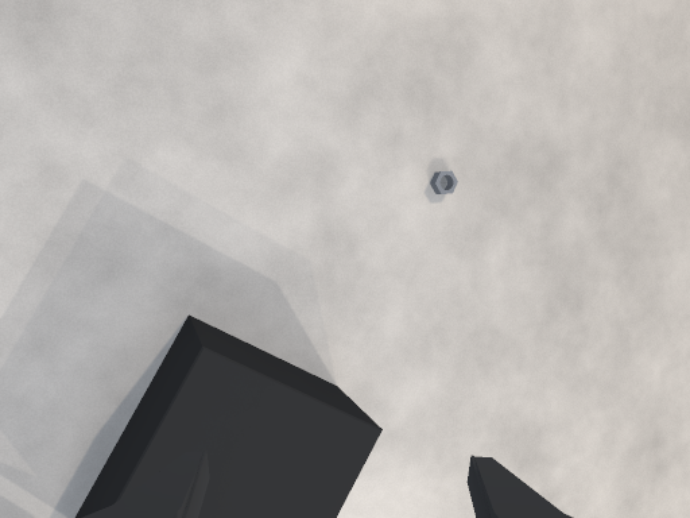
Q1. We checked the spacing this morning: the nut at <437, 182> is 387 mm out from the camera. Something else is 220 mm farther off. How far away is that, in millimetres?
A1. 607 mm.

